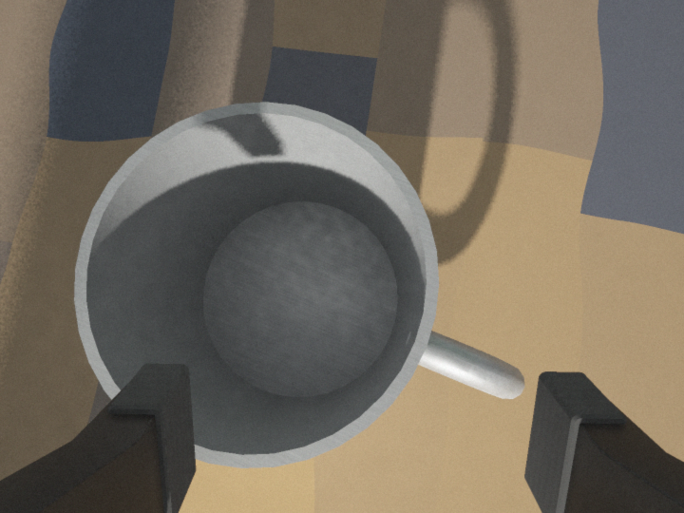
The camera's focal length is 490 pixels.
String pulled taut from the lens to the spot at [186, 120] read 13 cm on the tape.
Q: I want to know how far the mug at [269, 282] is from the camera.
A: about 21.8 cm
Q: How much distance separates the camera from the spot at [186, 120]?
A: 13 cm
